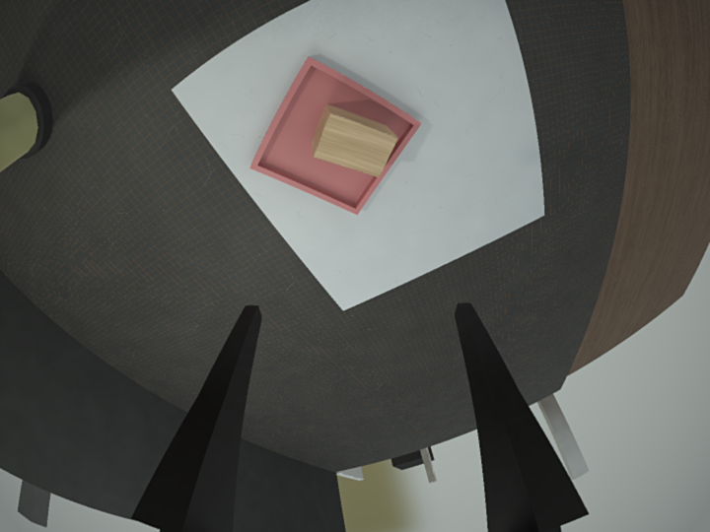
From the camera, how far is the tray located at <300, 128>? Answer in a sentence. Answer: Its depth is about 11.1 in.
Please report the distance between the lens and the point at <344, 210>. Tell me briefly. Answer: Maybe 13.9 in.
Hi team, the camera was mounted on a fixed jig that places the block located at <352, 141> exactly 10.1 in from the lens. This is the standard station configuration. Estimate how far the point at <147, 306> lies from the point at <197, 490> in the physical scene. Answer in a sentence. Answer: I get 17.1 in.
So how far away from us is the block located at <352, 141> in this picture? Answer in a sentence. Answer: That's 10.1 in.
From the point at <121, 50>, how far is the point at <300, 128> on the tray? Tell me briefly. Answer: Straight line: 8.1 in.
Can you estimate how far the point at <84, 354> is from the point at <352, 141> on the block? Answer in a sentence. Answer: It comes to 24.3 in.
